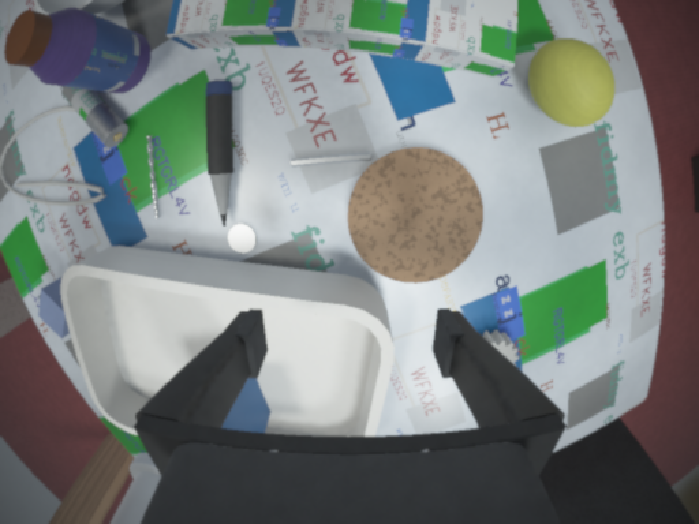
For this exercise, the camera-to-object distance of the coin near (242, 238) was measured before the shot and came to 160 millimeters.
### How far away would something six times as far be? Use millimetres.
960

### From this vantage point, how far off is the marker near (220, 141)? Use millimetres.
134

